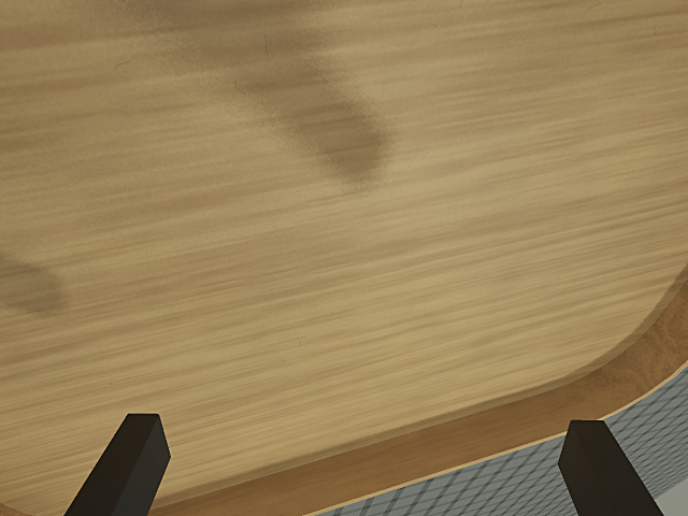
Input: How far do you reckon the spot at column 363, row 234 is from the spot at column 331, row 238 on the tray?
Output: 1 cm
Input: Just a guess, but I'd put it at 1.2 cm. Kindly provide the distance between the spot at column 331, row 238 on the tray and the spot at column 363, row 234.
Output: 1 cm
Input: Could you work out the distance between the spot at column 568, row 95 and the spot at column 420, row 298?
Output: 7.9 cm
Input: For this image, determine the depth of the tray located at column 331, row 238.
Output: 13.9 cm
